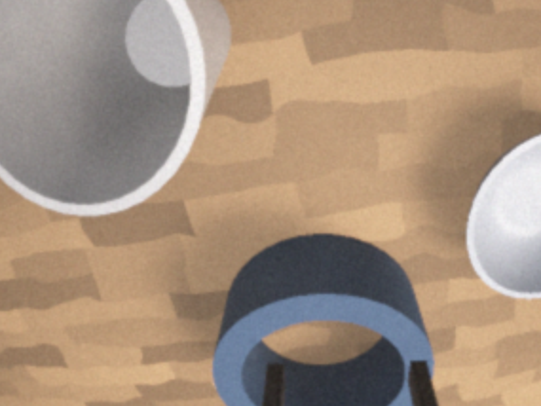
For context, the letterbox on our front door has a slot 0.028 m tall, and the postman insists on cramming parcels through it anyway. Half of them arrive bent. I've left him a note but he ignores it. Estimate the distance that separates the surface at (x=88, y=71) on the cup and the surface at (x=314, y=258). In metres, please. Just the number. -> 0.121
